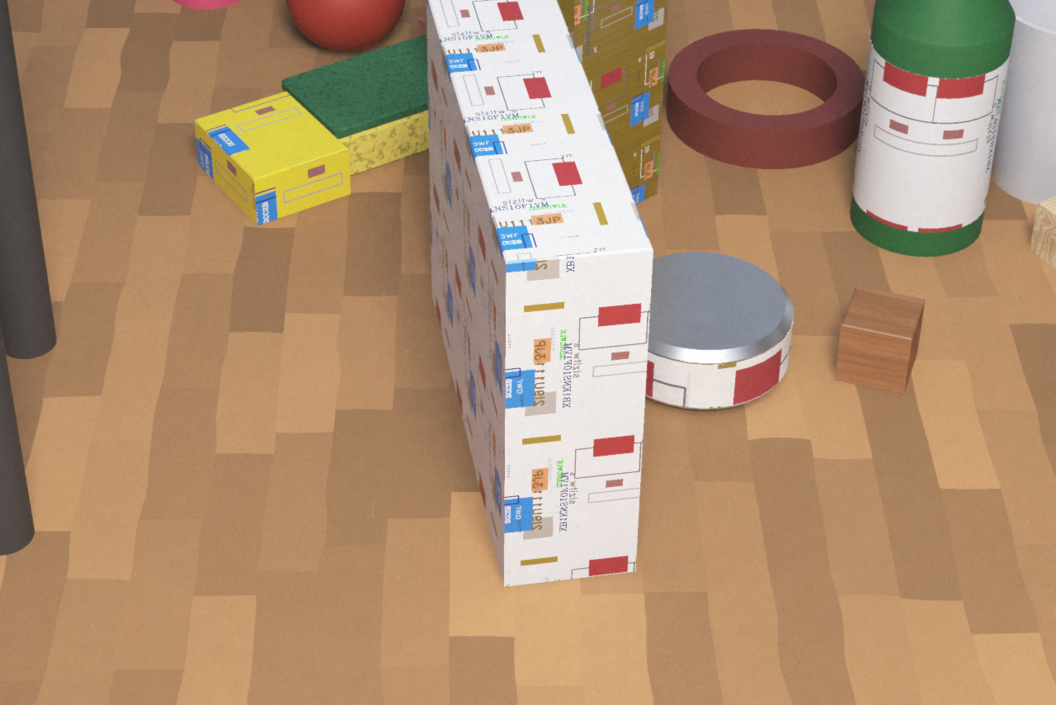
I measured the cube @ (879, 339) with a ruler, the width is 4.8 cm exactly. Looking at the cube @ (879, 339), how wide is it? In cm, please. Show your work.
True size ≈ 4.8 cm (given)
There's nothing to calculate: the width is 4.8 cm.
